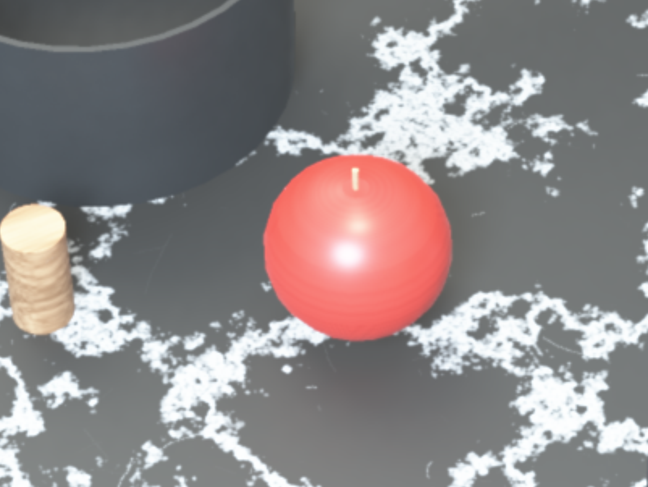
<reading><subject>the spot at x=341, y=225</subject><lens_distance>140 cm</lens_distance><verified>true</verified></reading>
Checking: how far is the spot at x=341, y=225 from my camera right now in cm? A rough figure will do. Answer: 140
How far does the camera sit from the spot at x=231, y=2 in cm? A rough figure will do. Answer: 145
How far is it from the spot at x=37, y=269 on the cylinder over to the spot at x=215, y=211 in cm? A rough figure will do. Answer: 10
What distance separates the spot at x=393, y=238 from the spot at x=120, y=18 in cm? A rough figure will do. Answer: 23
